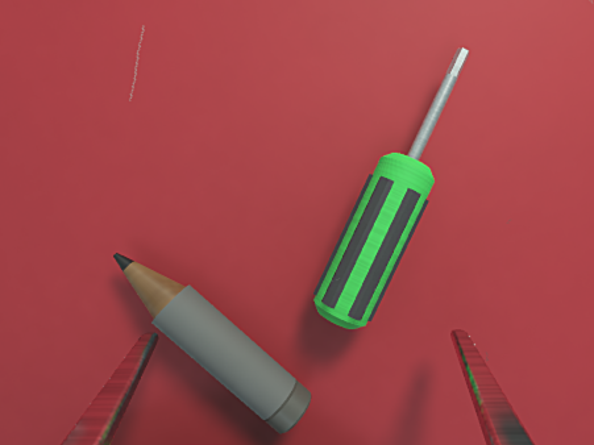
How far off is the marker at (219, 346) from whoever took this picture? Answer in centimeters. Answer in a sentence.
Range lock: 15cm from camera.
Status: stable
That's given as 15cm.
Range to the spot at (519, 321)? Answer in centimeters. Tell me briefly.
16.3cm.
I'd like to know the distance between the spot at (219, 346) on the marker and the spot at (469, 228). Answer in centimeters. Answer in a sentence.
I get 10.7cm.
